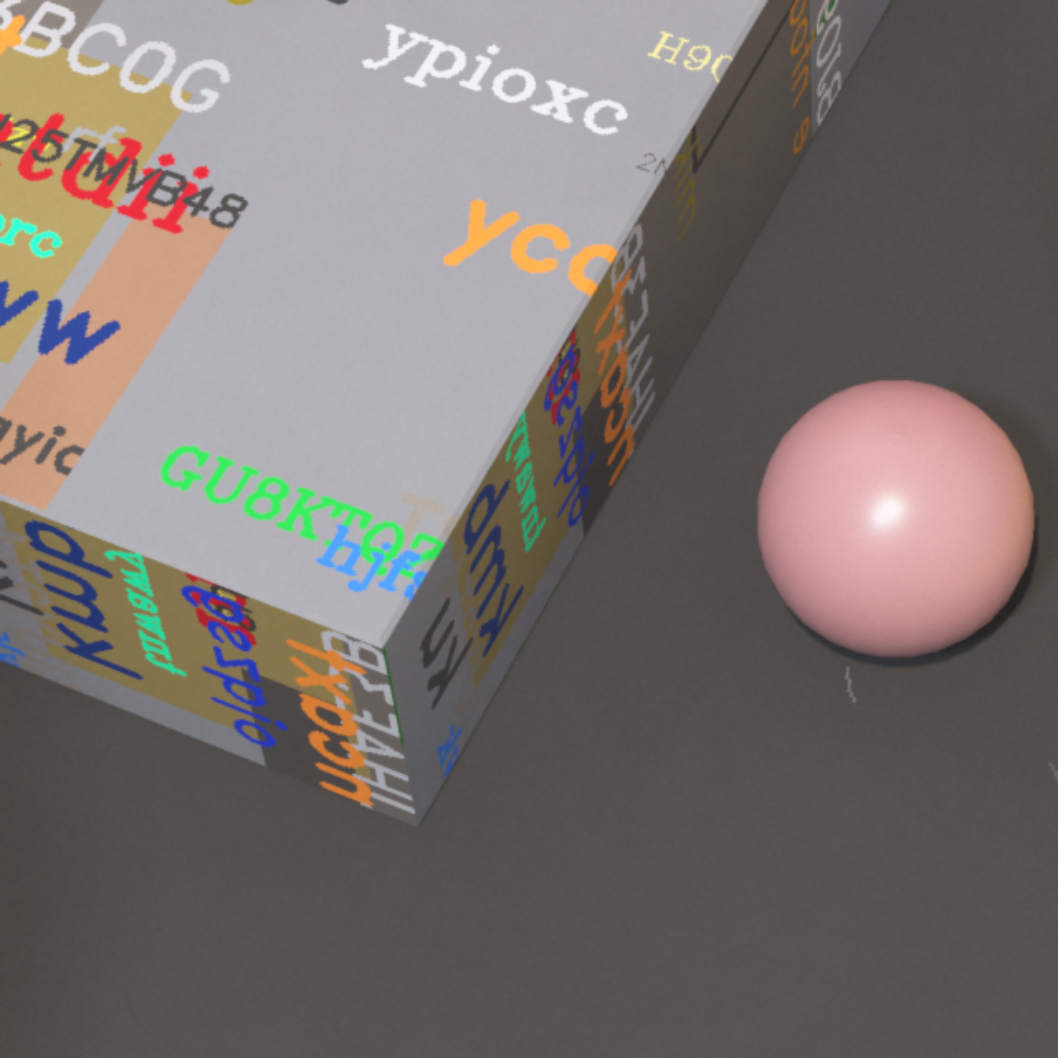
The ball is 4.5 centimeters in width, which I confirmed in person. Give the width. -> 4.5 centimeters
